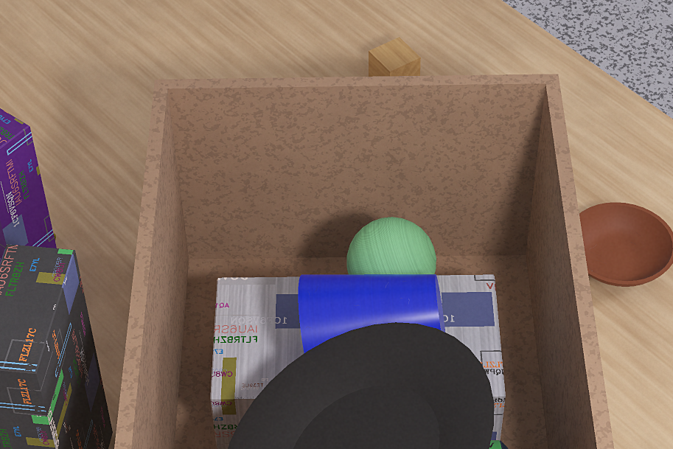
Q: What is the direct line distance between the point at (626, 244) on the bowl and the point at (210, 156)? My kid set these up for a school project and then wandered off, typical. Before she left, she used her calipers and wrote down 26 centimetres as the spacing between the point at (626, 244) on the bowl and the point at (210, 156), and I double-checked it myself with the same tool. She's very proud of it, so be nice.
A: 26 centimetres
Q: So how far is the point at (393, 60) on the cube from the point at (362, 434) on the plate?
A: ~36 centimetres
